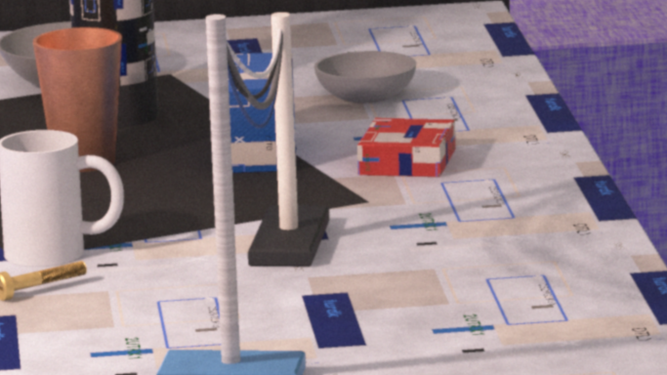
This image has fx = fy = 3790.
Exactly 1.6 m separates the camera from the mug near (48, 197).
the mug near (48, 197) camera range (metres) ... 1.6
